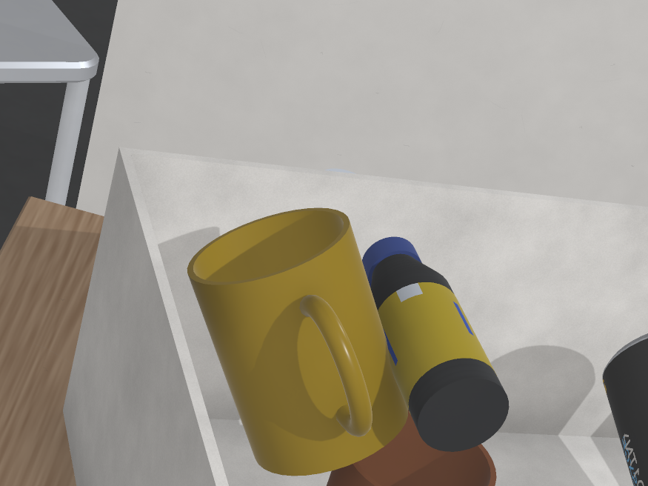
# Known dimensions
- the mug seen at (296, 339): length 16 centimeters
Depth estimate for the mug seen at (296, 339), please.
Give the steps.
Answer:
Actual size = 16.0 cm (from the question)
Opposite edges: (259, 219), (341, 467)
Size in pixels = sqrt((341 - 259)^2 + (467 - 219)^2) = 261 px
Focal length: about 1520 px
Distance = focal length * actual size / size in pixels = 1520 * 16.0 / 261 = 93.2 cm
